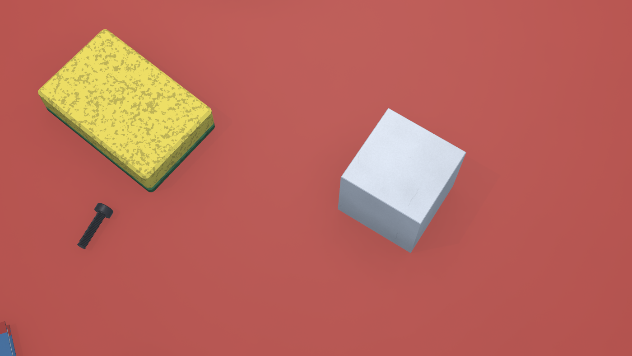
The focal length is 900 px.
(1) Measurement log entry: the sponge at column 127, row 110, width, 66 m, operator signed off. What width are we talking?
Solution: 66 m can't be right. It looks like about 66 mm.
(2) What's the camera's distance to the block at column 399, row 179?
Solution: 531 mm.
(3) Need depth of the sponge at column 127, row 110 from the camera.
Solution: 579 mm.
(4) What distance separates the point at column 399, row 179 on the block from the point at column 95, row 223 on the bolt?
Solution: 193 mm.
